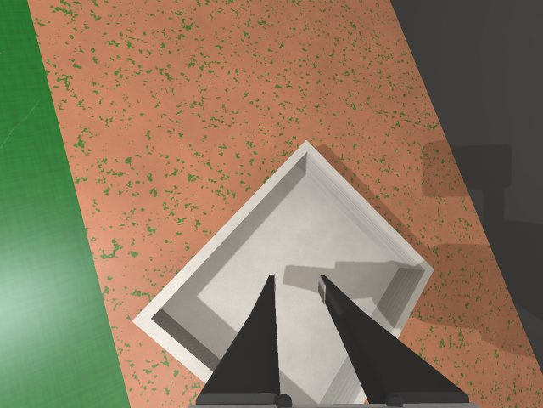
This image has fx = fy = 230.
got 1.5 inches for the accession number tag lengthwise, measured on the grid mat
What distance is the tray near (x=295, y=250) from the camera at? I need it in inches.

8 inches.

